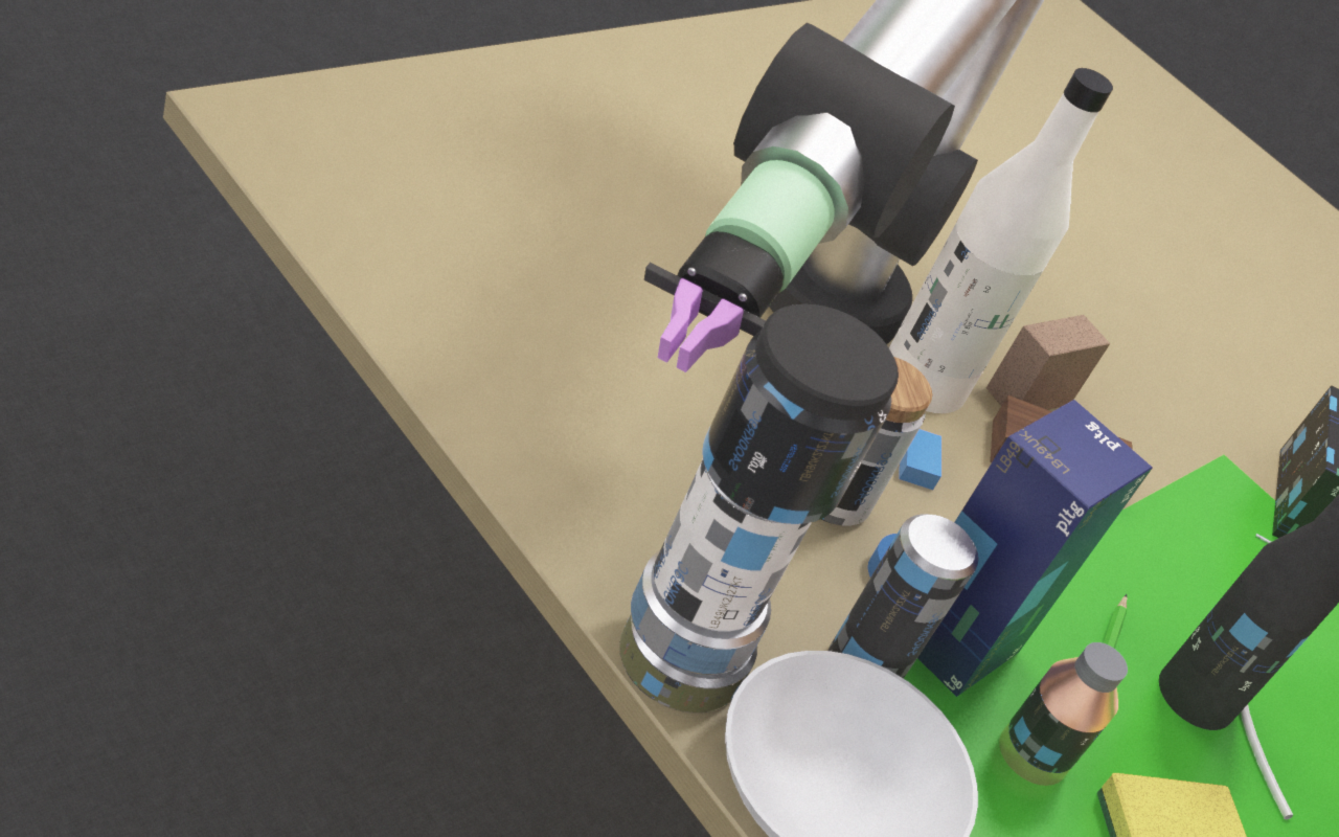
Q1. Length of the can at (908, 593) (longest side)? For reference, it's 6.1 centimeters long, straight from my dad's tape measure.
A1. According to the information above, 6.1 centimeters.

